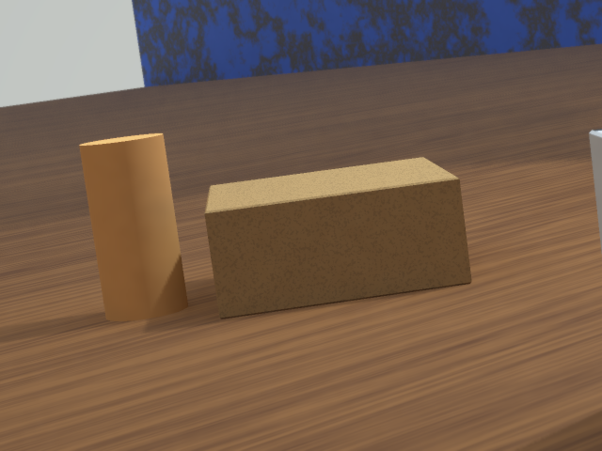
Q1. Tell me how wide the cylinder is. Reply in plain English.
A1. Maybe 3.6 centimetres.

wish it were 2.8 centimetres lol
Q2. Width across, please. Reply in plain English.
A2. 3.6 centimetres, roughly.

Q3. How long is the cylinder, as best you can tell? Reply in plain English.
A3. Approximately 8 centimetres.

